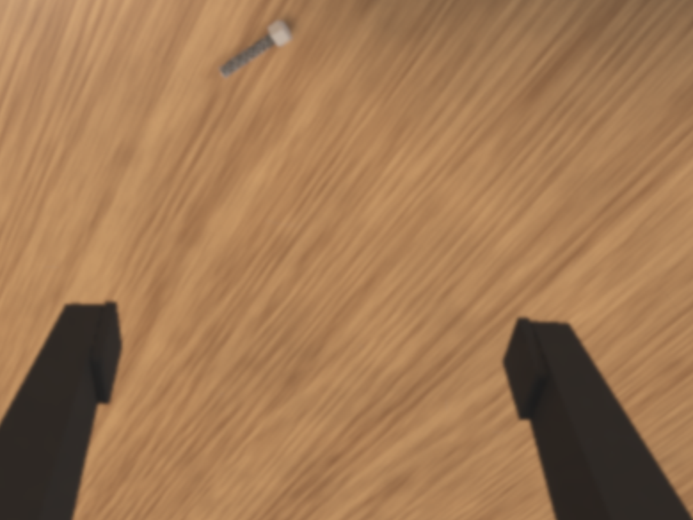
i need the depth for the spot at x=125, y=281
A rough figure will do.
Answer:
Maybe 28 centimeters.
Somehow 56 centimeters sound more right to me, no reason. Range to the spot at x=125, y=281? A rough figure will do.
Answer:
I'd estimate 28 centimeters.
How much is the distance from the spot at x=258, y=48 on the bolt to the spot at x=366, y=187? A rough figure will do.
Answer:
It comes to 6 centimeters.
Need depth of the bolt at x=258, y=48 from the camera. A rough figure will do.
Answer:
I'd say 22 centimeters.
